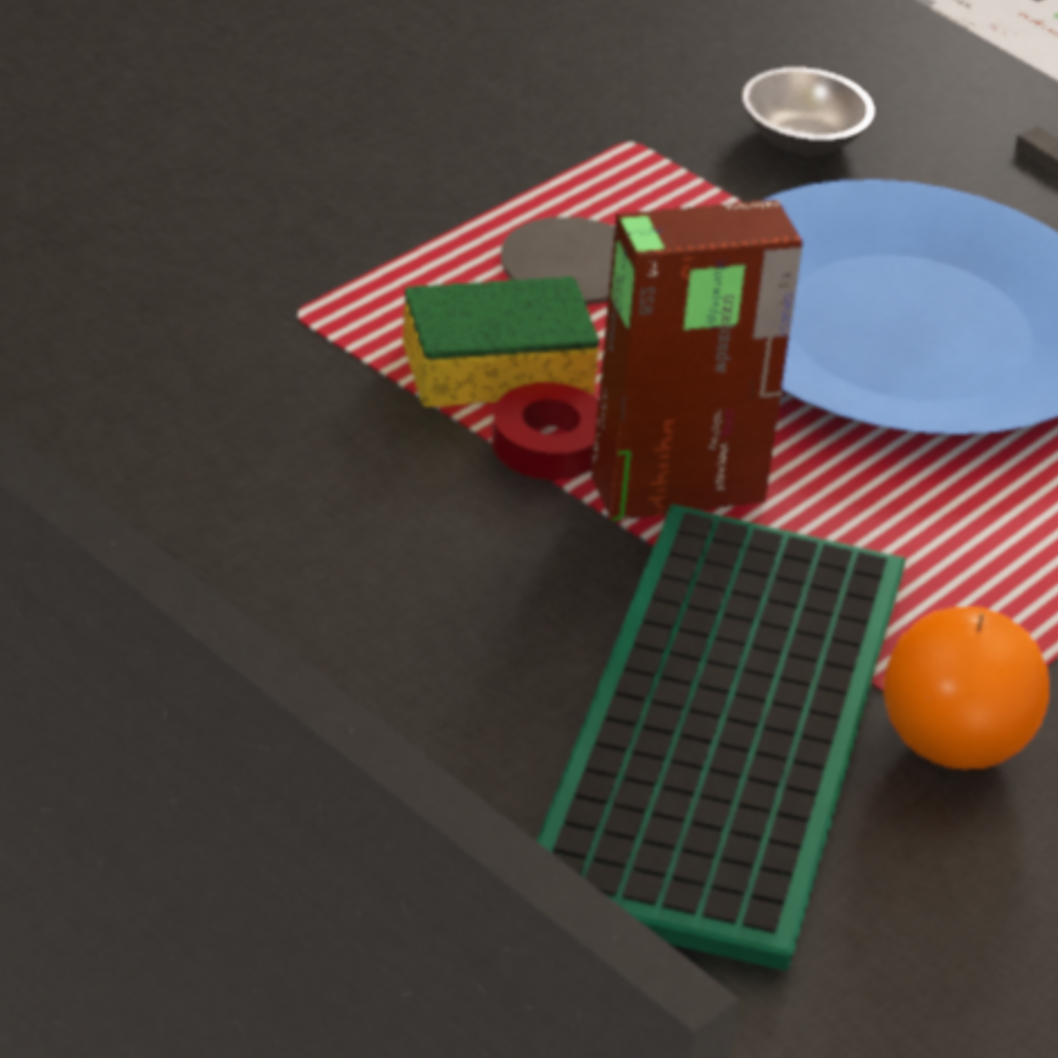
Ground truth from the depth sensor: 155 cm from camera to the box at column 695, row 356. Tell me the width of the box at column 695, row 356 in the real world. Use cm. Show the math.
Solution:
Depth = 155.0 cm (your figure)
Edges: (602, 351), (783, 368)
Apparent size = sqrt((783 - 602)^2 + (368 - 351)^2) = 182 px
Focal length ≈ 2980 px
Physical size = depth * apparent size / focal length = 155.0 * 182 / 2980 = 9.5 cm
